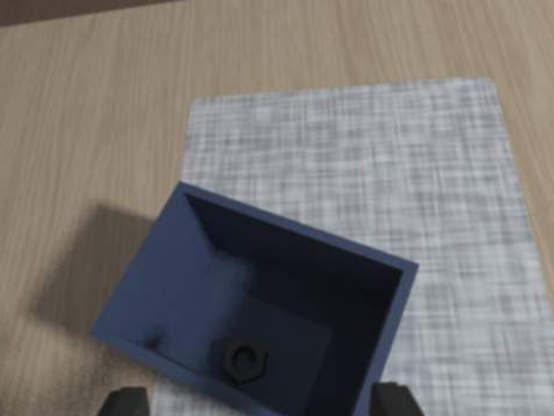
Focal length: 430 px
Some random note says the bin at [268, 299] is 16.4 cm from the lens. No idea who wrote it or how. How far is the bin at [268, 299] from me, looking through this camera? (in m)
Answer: around 0.229 m
